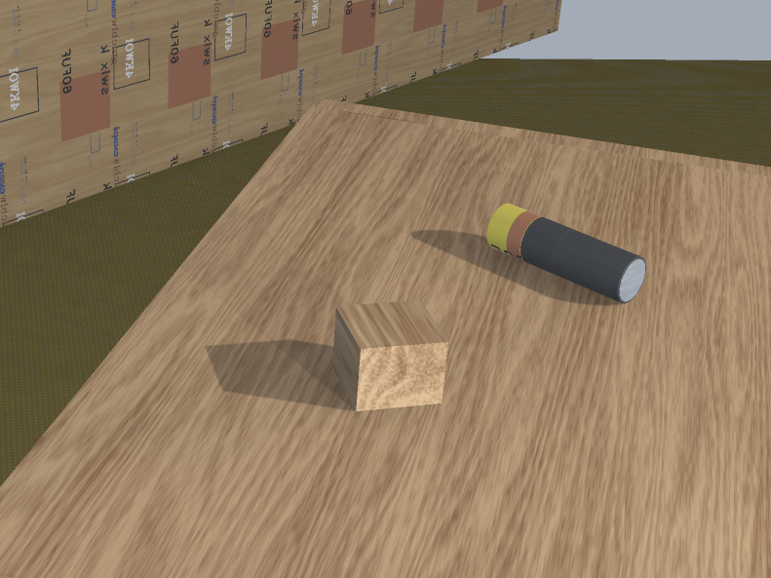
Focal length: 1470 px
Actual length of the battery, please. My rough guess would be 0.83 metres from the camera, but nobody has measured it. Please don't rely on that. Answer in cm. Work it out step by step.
Distance ≈ 62.6 cm
Edge pixels: (490, 221), (642, 284)
Span in pixels = √((642 − 490)² + (284 − 221)²) = 165 px
Actual span = distance × span in pixels ÷ focal length = 62.6 × 165 ÷ 1470 = 7.0 cm
